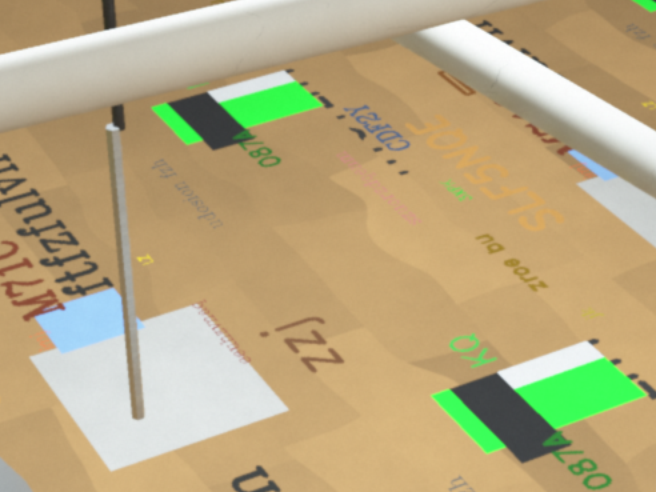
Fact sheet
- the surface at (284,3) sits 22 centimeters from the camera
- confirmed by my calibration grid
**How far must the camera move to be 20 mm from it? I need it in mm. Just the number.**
200

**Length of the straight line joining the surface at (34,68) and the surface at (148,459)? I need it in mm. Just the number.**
276

